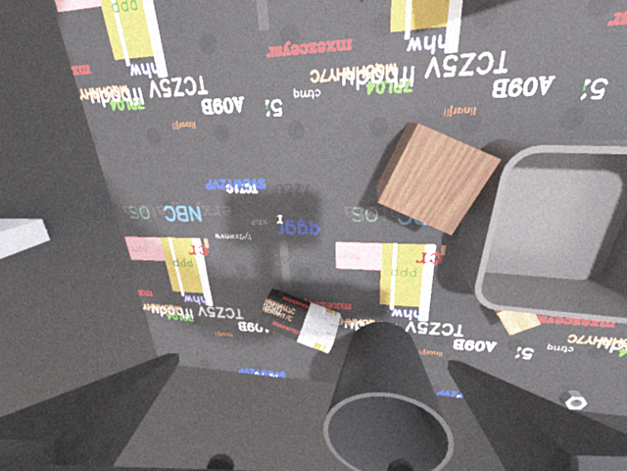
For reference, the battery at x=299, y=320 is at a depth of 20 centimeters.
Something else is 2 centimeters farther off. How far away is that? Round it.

22 centimeters

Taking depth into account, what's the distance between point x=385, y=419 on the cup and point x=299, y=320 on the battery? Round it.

roughly 9 centimeters

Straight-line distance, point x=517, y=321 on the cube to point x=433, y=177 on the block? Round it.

roughly 11 centimeters

